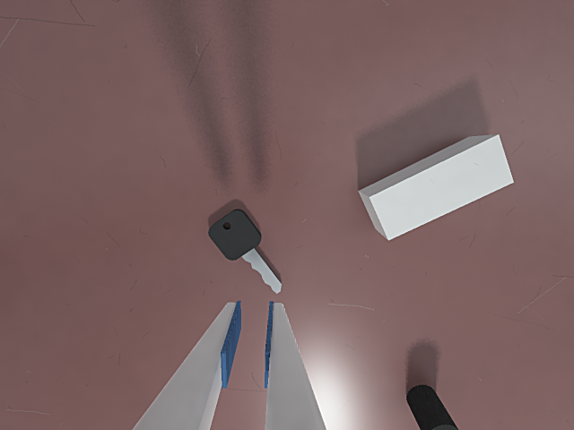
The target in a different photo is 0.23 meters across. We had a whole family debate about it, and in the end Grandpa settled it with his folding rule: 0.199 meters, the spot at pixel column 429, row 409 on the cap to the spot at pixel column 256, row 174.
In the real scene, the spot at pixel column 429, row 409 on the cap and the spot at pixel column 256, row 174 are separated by 0.199 meters, point to point.
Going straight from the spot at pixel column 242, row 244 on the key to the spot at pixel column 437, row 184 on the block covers 0.119 meters.
